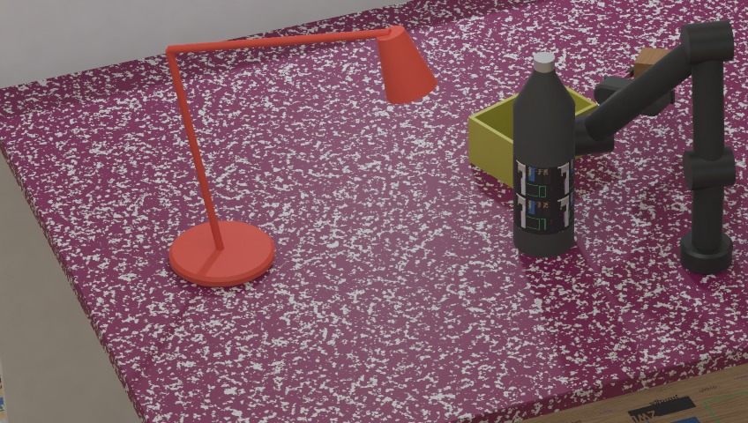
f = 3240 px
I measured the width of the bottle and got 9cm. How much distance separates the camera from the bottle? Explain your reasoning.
True size = 9.0 cm (from the question)
Edges: (513, 155), (574, 155)
Size in the image = 574 − 513 = 61 px
Distance = focal length × true size ÷ size in the image = 3240 × 9.0 ÷ 61 = 478.0 cm
